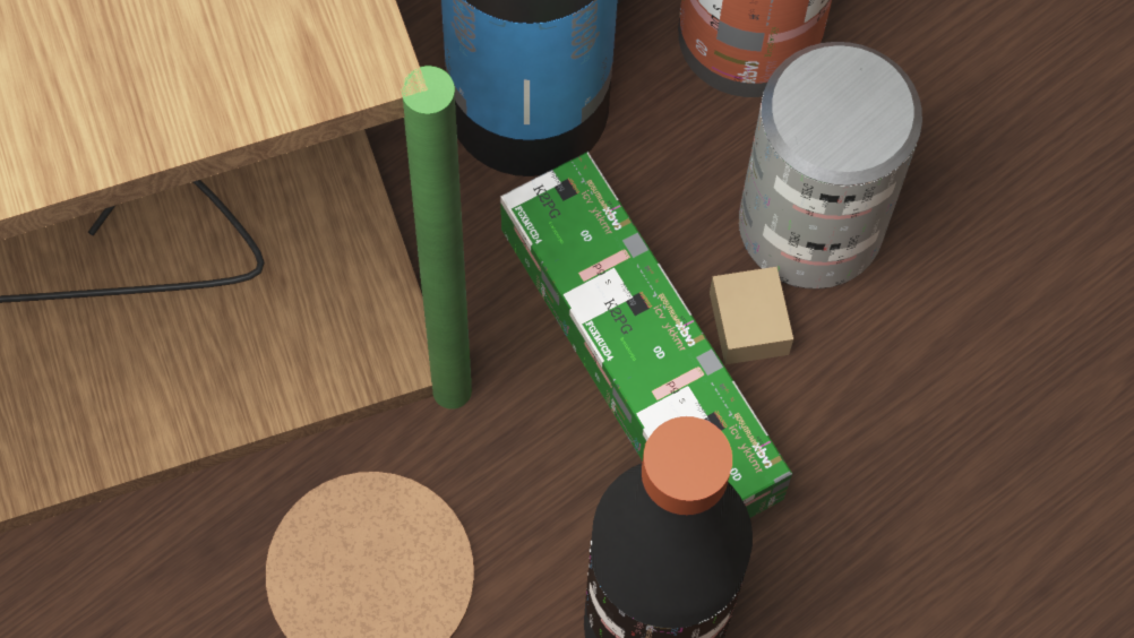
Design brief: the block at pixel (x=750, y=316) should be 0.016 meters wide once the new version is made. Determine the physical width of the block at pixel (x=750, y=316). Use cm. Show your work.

Depth ≈ 105.3 cm
Edges: (717, 322), (785, 308)
Span in pixels = √((785 − 717)² + (322 − 308)²) = 69 px
Focal length ≈ 2380 px
True span = depth × span in pixels ÷ focal length = 105.3 × 69 ÷ 2380 = 3.1 cm
